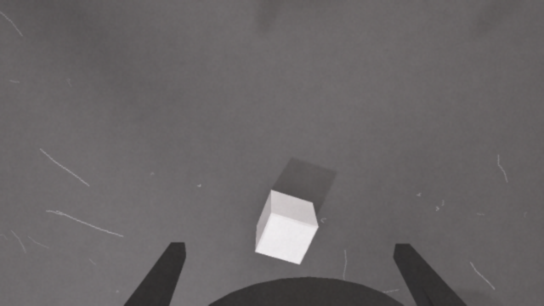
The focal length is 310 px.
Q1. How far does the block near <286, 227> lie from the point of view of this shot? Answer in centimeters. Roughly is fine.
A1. roughly 21 centimeters

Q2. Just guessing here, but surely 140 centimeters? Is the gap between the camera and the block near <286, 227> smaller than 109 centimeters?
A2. yes

